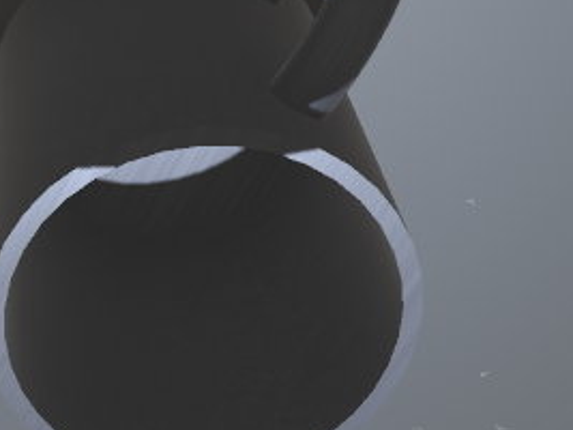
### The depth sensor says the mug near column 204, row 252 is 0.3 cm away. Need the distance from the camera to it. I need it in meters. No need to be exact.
That 0.3 cm doesn't fit this picture. I'd estimate 0.3 m.

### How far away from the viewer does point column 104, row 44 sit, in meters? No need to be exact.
around 0.24 m

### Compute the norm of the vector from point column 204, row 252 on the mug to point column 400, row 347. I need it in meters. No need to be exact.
around 0.07 m

